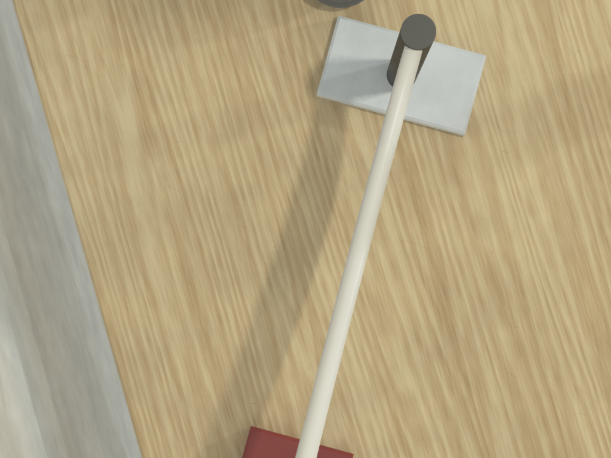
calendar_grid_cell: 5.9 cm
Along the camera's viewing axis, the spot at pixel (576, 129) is 146 cm out.
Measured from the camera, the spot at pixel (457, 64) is 145 cm away.
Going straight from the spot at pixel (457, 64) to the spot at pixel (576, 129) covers 10 cm.
